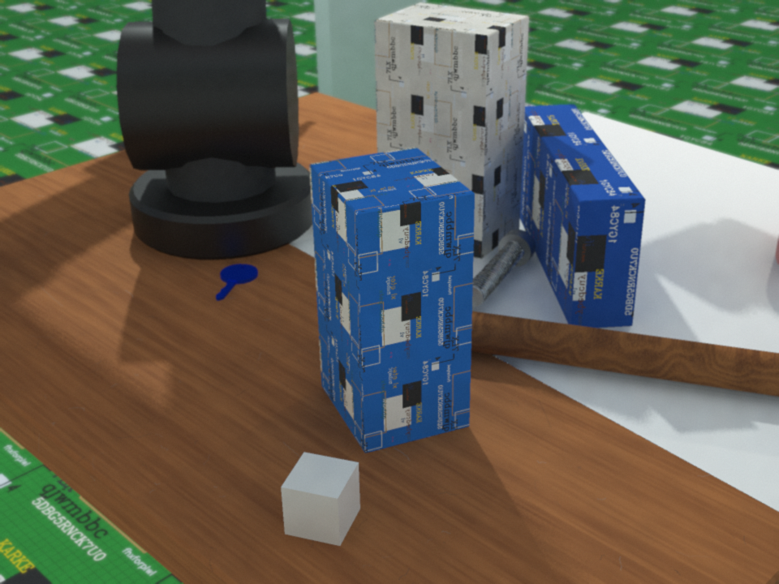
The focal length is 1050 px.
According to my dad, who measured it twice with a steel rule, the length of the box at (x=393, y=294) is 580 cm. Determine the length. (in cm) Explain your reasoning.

580 cm can't be right, so I'll go by the picture.
Distance from the camera: about 56.8 cm
Opposite edges: (390, 151), (406, 442)
Apparent span = sqrt((406 - 390)^2 + (442 - 151)^2) = 291 px
Physical span = distance from the camera * apparent span / focal length = 56.8 * 291 / 1050 = 15.7 cm
